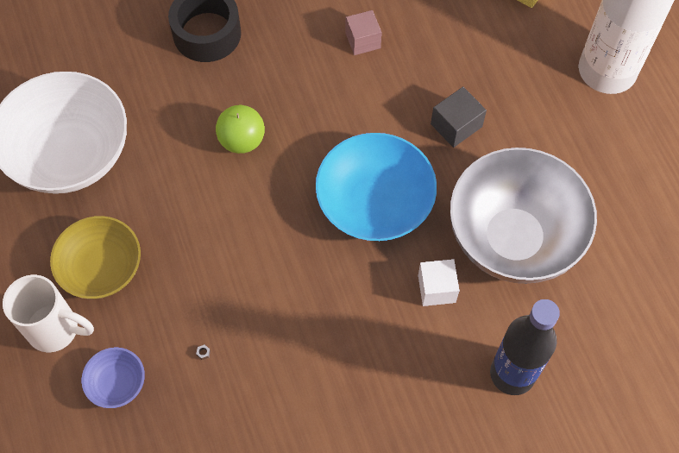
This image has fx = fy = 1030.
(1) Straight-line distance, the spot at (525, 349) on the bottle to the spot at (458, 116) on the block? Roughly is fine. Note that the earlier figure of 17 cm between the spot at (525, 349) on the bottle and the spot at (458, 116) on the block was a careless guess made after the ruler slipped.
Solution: Approx. 39 cm.
